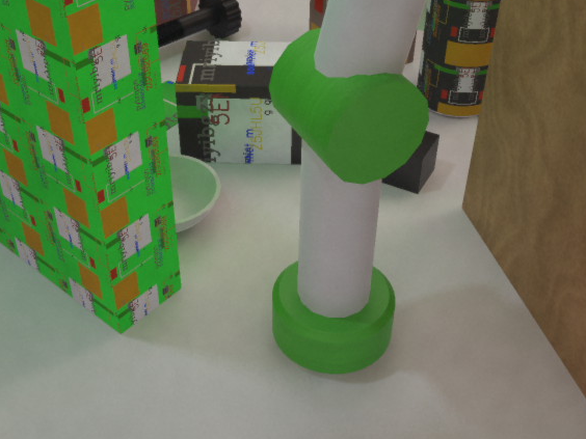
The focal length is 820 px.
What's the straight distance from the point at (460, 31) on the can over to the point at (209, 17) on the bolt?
Roughly 248 mm in a straight line.

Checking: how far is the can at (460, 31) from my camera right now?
About 634 mm from the camera.

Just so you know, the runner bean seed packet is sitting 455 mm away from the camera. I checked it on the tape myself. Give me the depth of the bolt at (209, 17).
Depth: 762 mm.

